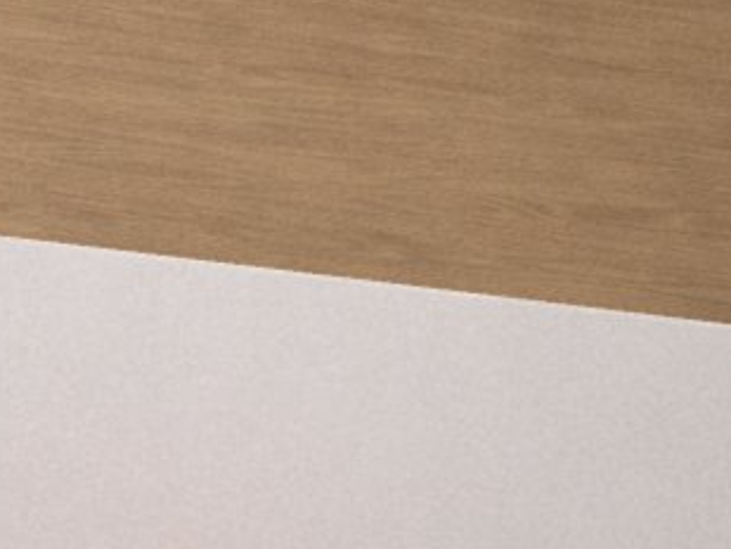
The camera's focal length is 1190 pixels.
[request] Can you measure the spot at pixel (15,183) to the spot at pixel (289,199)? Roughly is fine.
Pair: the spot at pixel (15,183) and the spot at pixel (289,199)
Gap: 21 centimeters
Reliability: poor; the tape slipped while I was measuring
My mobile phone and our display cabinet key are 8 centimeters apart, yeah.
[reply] about 25 centimeters
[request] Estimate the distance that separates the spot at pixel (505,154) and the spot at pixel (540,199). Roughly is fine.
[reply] about 6 centimeters
